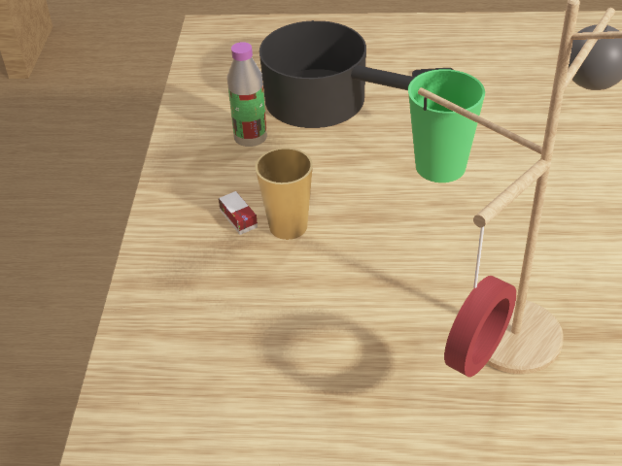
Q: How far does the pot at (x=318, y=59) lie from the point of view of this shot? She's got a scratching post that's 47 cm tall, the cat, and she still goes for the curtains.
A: 156.8 cm
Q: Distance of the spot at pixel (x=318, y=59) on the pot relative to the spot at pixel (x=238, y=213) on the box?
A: 40.2 cm
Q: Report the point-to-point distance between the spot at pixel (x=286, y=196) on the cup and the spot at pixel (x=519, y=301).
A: 33.2 cm
